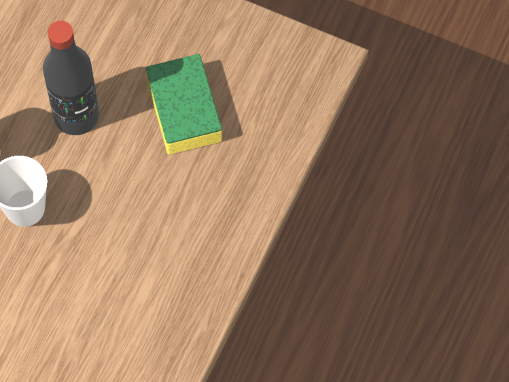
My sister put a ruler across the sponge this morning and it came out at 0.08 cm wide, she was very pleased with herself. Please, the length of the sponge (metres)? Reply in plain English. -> around 0.12 m
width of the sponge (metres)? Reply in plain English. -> About 0.08 m, going by the photo. Is 0.08 cm a typo?
